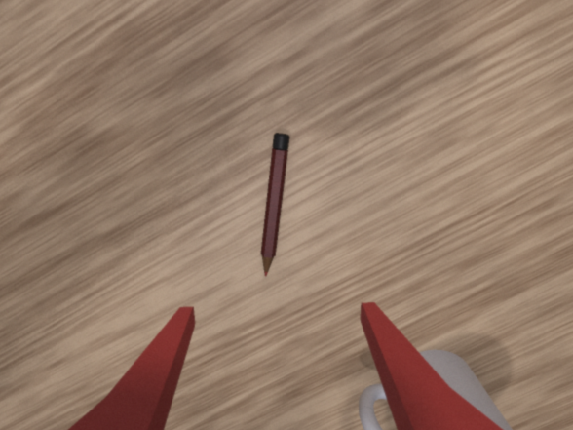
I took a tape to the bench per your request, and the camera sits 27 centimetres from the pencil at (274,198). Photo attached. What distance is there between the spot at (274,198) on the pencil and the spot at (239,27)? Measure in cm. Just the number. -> 10.8
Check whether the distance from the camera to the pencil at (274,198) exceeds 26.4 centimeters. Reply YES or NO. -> YES
